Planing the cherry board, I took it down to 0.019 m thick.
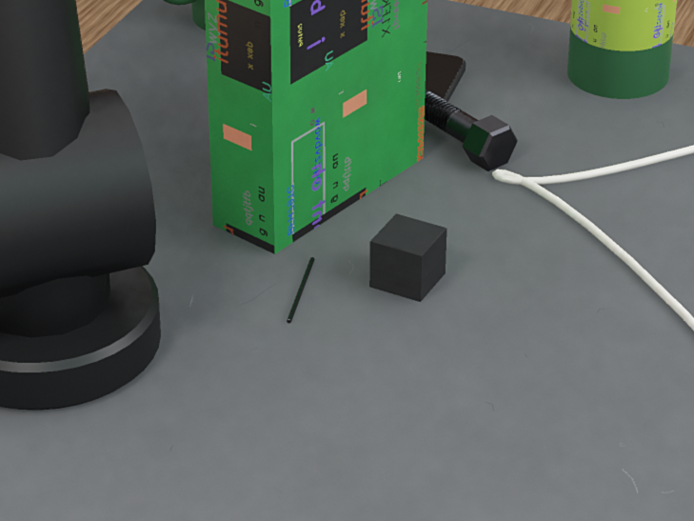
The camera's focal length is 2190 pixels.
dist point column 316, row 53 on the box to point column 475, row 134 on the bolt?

0.17 m

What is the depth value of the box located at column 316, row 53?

1.4 m

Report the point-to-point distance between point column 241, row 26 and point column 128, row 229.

0.17 m

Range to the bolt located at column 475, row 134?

1.52 m

